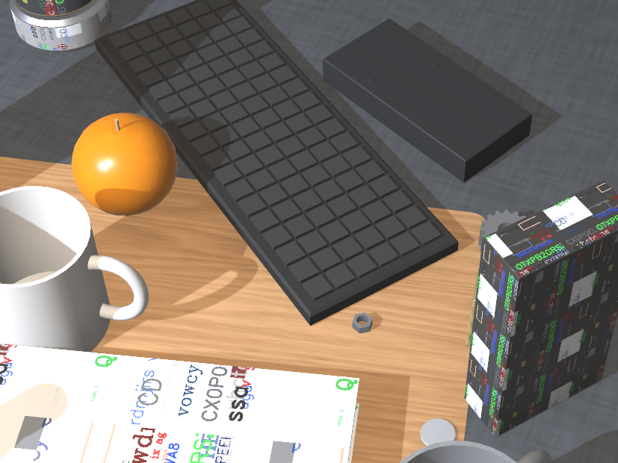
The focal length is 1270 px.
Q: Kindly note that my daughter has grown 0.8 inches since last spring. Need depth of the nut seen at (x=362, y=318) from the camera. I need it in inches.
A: Approximately 35.8 inches
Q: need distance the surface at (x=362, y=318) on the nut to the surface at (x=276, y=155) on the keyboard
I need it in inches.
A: Approximately 6.5 inches
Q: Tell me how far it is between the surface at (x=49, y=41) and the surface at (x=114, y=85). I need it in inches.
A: Approximately 2.9 inches
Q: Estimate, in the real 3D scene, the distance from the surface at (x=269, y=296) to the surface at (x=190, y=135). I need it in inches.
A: Approximately 6.5 inches
